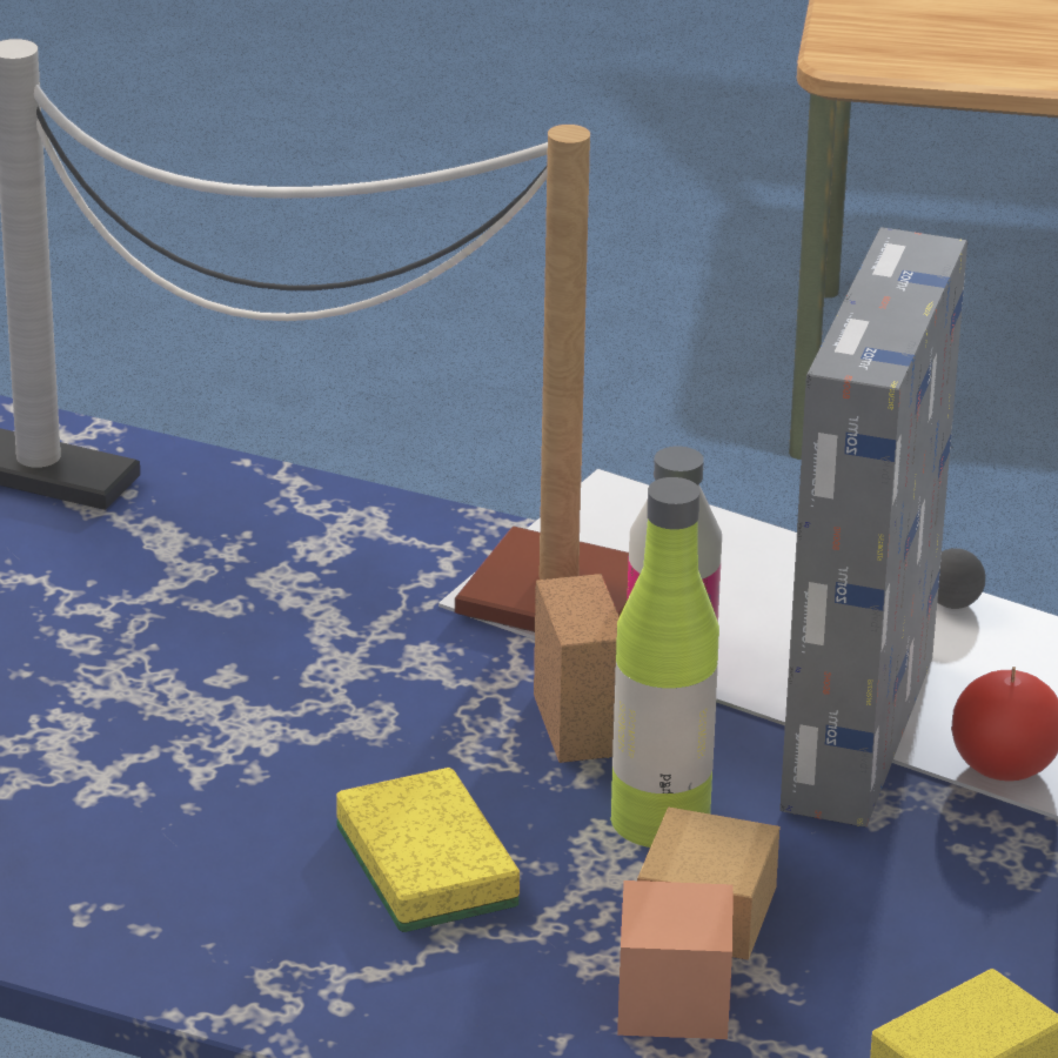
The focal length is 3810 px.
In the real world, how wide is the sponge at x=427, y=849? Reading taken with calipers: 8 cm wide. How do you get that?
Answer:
Real size = 8.0 cm, as given
No estimate is needed, so the answer is 8.0 cm.
